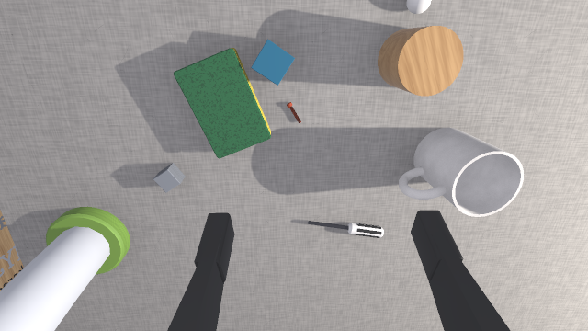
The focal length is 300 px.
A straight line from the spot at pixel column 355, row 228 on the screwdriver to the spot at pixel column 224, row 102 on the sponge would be 22.7 centimetres long.
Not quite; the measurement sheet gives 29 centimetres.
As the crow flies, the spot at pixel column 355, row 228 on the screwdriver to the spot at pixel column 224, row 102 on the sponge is 29 centimetres.
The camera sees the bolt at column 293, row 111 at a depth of 43.4 centimetres.
